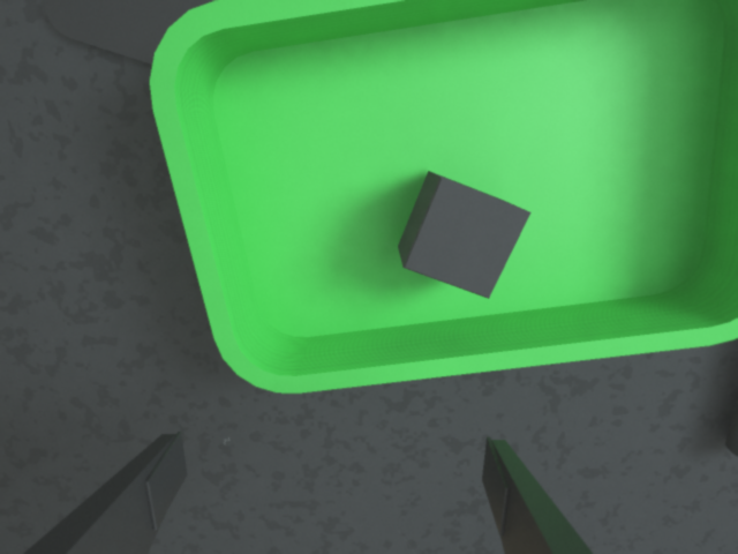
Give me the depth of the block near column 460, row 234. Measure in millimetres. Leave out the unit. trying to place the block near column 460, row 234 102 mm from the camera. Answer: 155
